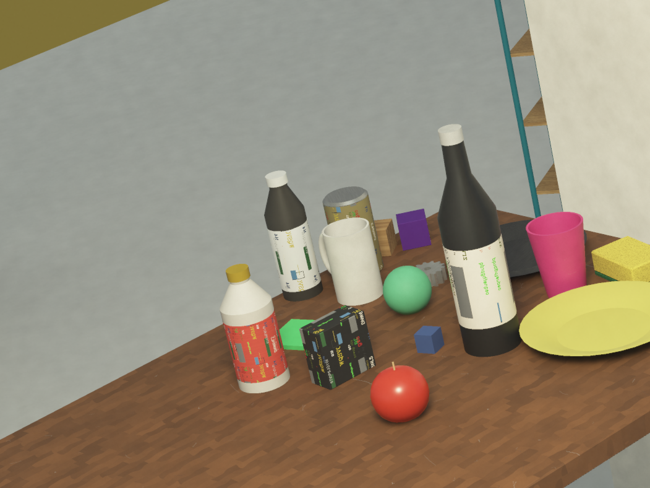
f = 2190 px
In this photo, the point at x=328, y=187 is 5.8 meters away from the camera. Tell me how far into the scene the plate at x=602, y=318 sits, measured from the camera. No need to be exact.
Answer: about 2.8 meters
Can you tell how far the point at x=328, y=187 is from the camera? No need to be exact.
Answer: 5.8 meters
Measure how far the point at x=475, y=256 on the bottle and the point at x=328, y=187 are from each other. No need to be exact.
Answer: about 3.1 meters
